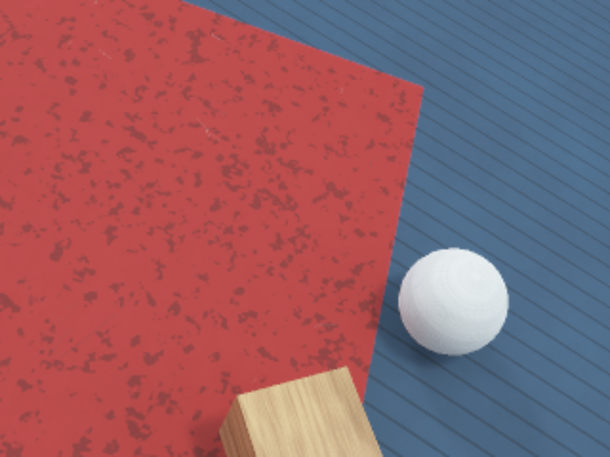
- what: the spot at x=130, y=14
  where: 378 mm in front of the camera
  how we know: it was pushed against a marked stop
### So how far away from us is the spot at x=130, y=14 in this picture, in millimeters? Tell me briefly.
The camera is 378 mm from the spot at x=130, y=14.

